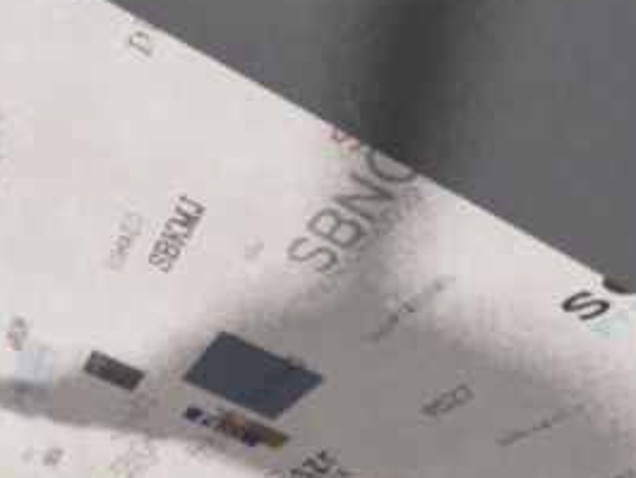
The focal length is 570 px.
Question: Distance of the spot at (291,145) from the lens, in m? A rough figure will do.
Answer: 0.09 m

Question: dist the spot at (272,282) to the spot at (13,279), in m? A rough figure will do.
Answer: 0.06 m

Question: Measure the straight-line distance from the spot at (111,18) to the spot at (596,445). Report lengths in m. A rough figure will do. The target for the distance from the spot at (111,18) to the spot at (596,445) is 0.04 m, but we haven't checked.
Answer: 0.12 m

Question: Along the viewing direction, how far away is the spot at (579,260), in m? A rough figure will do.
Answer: 0.1 m

